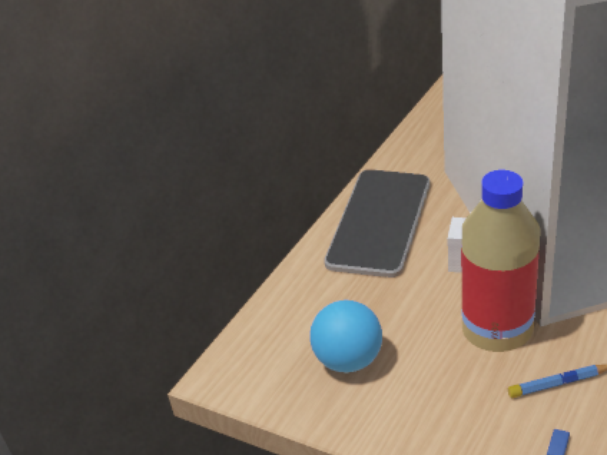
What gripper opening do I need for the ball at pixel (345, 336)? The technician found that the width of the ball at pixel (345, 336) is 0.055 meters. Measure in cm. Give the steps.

Real size = 5.5 cm, as given
So the width is 5.5 cm.
